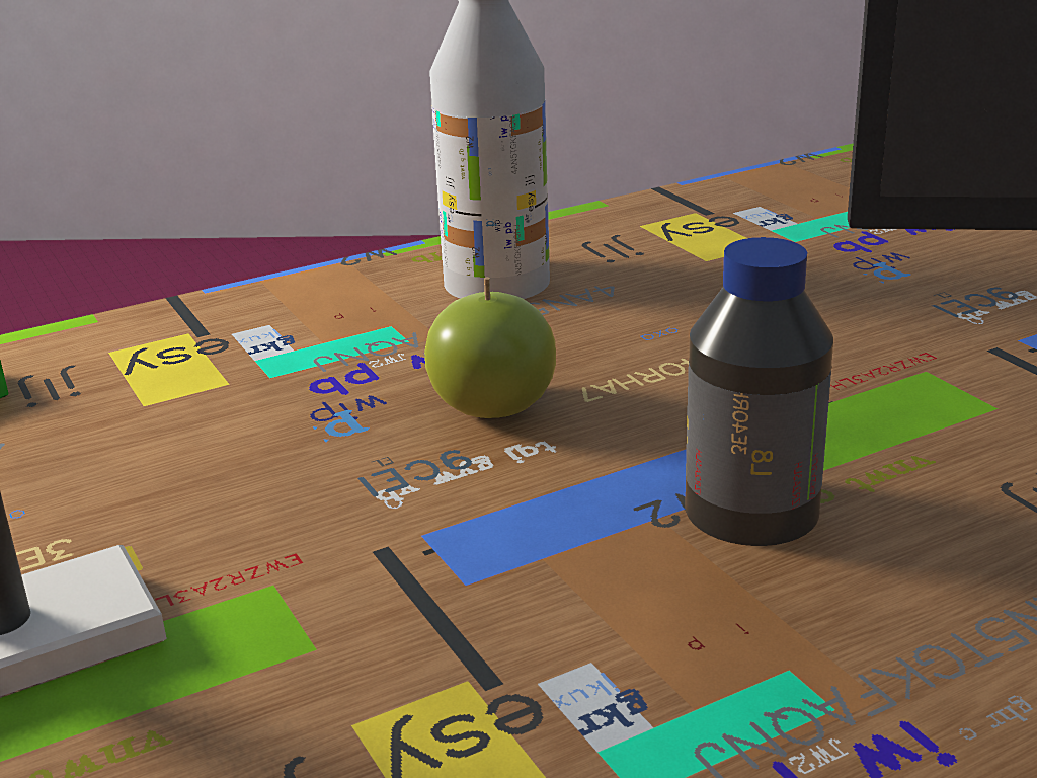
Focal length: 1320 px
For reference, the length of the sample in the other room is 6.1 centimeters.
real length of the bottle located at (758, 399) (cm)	11.8
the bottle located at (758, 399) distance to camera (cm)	48.2
